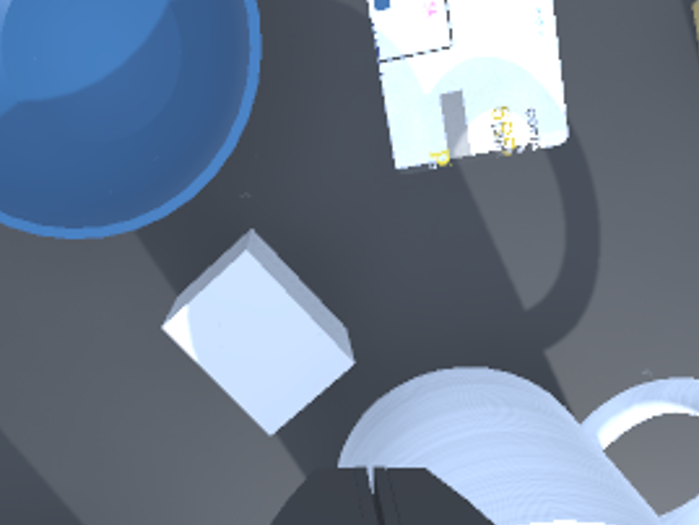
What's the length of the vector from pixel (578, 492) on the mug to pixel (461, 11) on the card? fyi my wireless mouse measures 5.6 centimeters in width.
14.4 centimeters

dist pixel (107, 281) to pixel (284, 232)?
6.1 centimeters

